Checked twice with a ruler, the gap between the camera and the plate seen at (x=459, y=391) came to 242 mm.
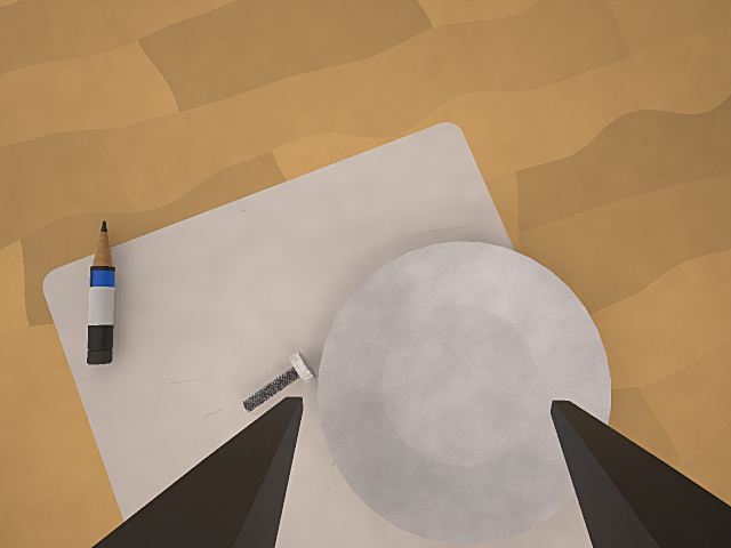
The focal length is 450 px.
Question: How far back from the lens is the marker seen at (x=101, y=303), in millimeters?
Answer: 241 mm

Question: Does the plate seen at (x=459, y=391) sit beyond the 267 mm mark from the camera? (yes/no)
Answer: no

